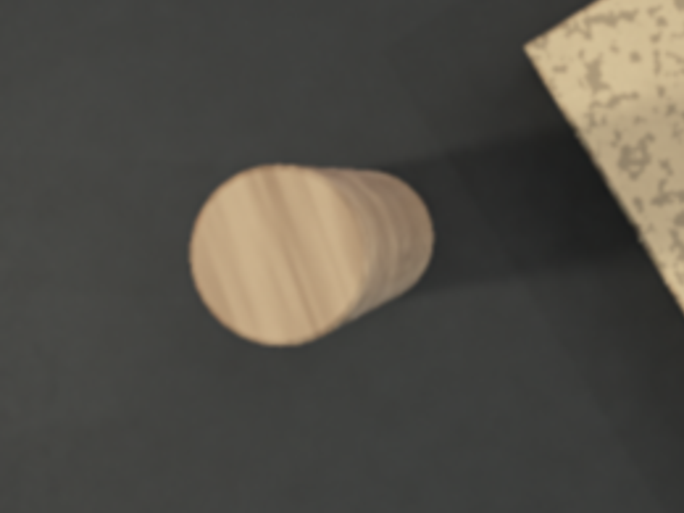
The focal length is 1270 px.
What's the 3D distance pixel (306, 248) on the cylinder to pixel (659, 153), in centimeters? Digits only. 7.1
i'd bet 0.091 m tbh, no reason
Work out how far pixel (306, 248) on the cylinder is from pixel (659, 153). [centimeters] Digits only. 7.1
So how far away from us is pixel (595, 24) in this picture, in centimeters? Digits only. 21.8
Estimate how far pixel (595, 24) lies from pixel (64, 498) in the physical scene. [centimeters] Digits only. 14.1
